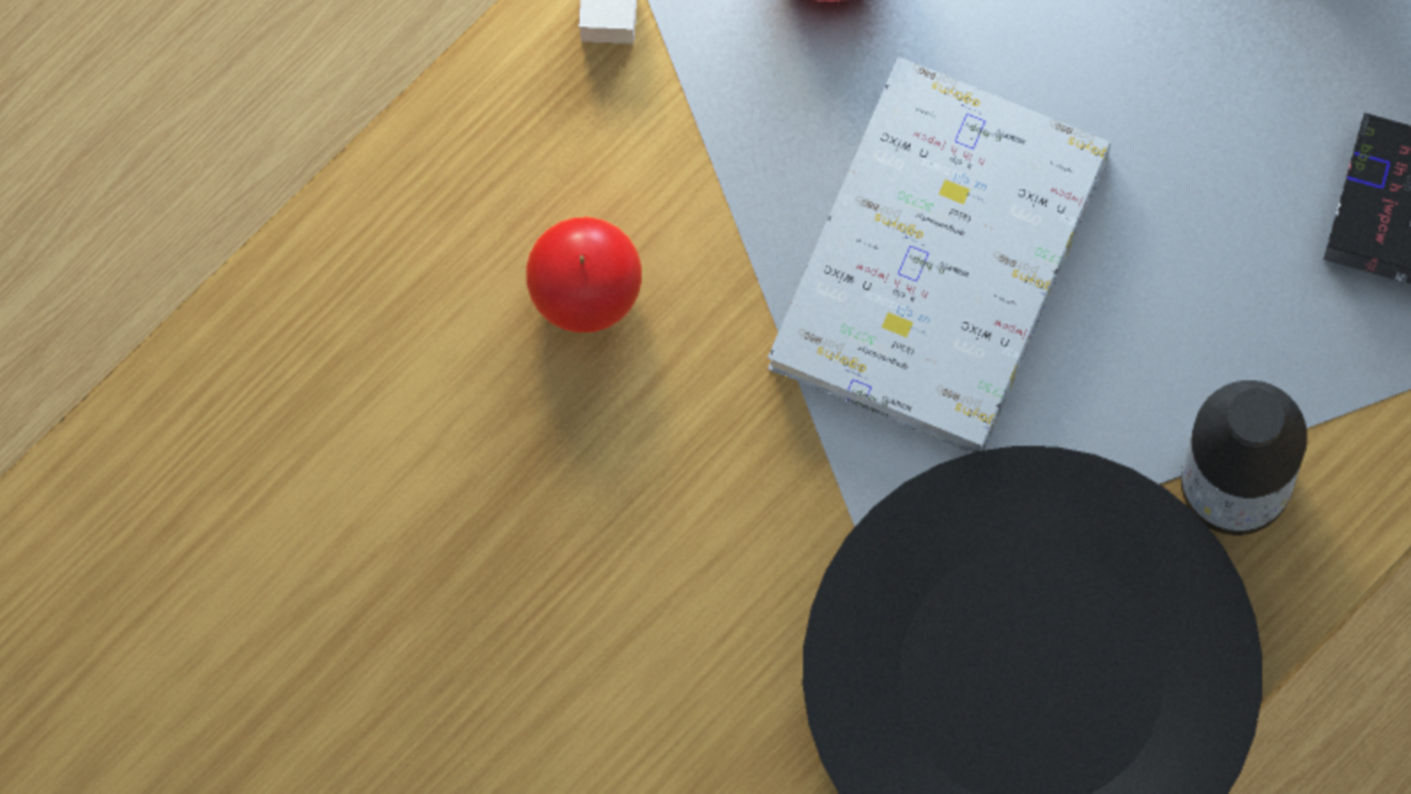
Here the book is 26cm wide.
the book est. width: 26cm
